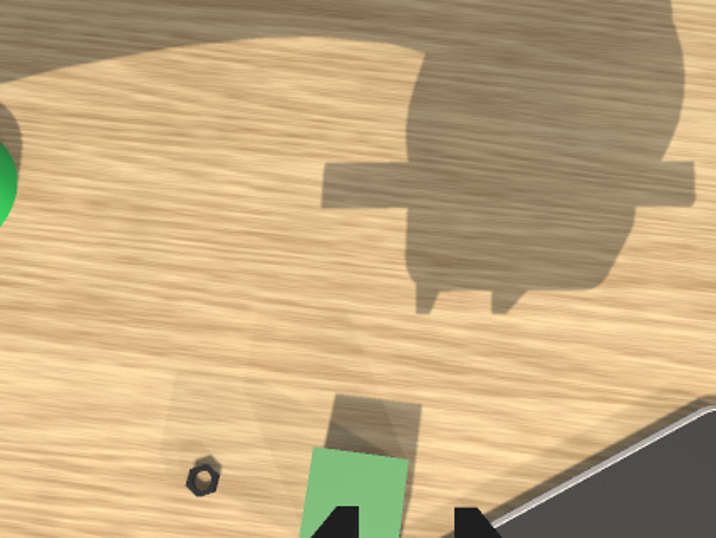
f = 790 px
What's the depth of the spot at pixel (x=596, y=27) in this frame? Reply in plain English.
The spot at pixel (x=596, y=27) has a depth from the camera of 318 mm.
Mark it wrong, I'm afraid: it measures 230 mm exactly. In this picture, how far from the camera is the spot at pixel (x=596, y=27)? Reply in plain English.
The camera sees the spot at pixel (x=596, y=27) at a depth of 230 mm.
